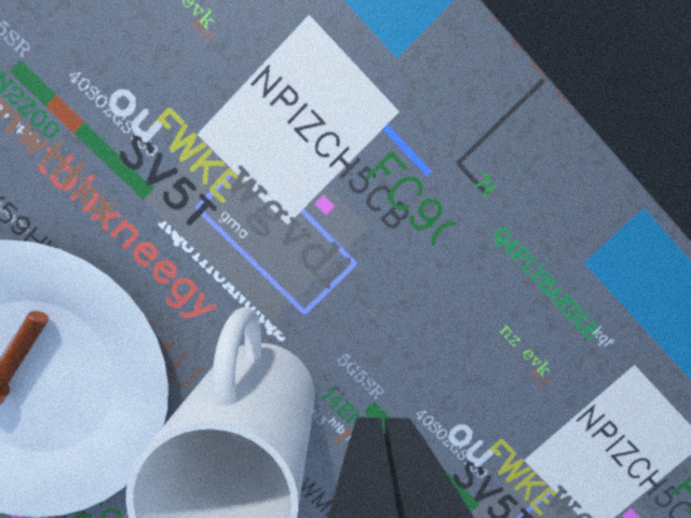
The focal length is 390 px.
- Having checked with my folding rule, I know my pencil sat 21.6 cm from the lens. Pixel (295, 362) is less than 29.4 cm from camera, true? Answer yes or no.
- yes
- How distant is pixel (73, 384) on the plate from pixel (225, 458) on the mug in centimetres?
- 11.4 cm
